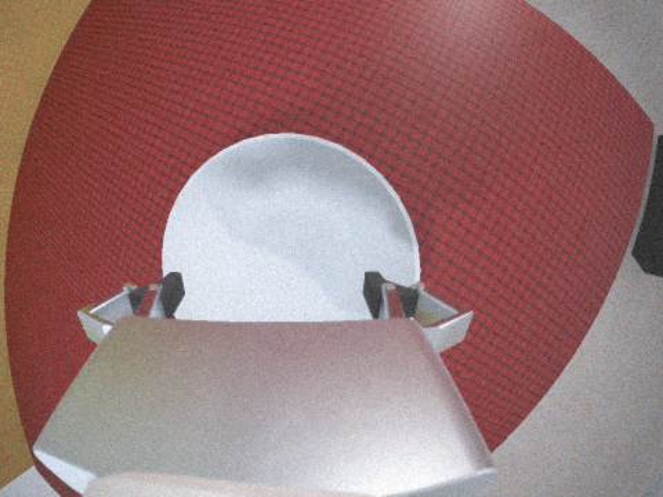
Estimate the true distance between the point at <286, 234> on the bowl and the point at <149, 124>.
17.8 centimetres
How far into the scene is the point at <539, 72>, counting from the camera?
18.2 centimetres
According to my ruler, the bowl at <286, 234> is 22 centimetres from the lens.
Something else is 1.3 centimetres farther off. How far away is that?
23.3 centimetres
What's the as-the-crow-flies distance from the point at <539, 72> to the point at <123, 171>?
41.6 centimetres
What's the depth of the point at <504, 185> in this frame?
20.2 centimetres
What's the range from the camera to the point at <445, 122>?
20.1 centimetres
